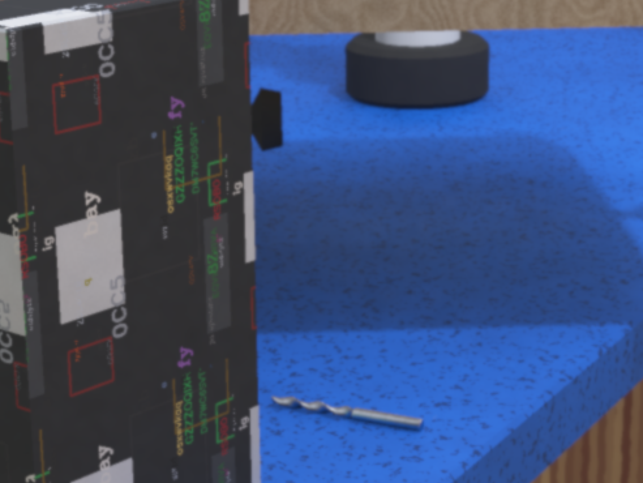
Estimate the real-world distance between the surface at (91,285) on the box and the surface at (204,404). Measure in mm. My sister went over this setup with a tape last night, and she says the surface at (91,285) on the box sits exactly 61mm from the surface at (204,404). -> 61mm.
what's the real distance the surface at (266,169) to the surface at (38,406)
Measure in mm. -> 520mm.
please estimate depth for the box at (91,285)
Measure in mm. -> 515mm.
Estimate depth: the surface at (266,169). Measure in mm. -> 1019mm.
